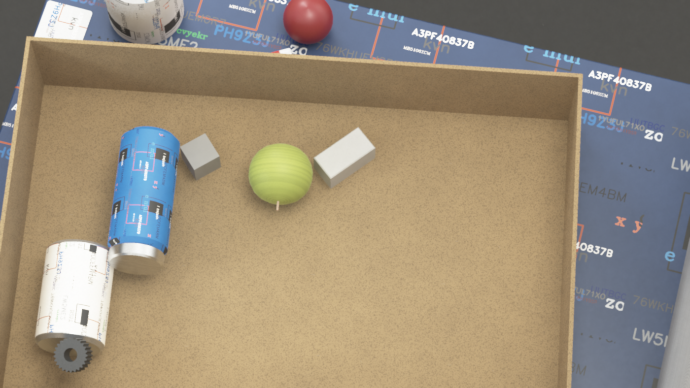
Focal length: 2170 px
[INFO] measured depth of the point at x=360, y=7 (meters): 2.49
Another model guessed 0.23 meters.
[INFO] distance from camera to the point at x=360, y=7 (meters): 2.49
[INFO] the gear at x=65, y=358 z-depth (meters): 2.25
